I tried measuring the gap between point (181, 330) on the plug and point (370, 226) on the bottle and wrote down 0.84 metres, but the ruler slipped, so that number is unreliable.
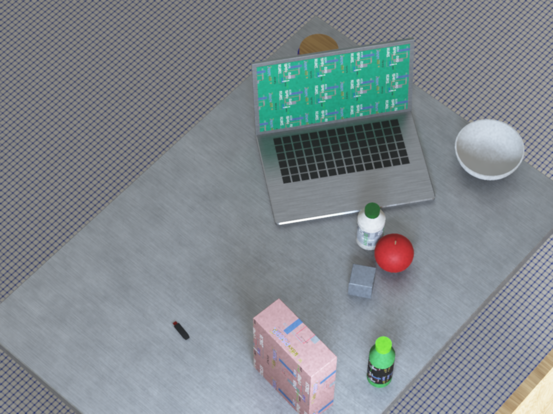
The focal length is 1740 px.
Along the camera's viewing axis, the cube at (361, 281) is 3.38 metres out.
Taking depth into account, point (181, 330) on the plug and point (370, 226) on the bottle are 0.42 metres apart.
